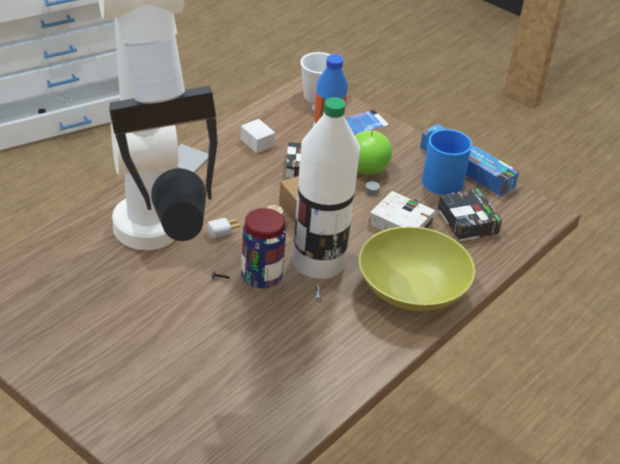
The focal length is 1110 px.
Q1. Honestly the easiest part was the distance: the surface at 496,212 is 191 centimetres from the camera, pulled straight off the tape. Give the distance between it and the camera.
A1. Seen from the camera, the surface at 496,212 lies at a depth of 191 centimetres.

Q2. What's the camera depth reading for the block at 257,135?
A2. The camera is separated from the block at 257,135 by 203 centimetres.

